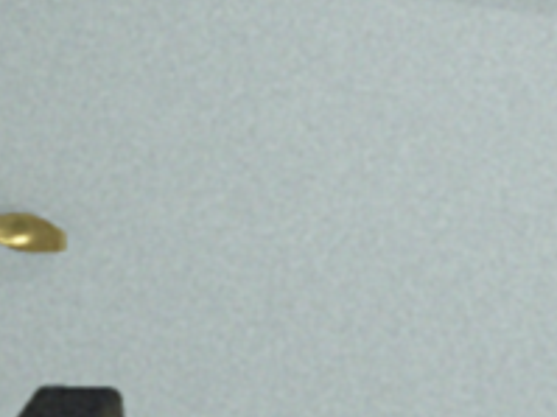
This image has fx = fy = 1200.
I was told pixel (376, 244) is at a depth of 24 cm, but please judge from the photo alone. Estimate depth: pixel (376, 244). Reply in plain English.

33.8 cm from the camera.

